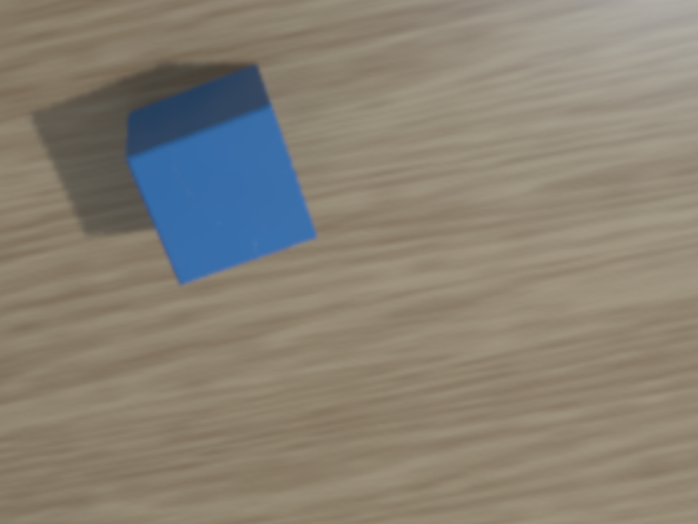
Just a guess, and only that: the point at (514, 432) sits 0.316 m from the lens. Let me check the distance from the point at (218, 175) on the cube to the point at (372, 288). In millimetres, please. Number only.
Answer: 72
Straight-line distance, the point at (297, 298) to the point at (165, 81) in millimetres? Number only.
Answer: 70
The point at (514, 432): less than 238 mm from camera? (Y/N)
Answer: N
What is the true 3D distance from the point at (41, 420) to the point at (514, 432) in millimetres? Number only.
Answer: 137
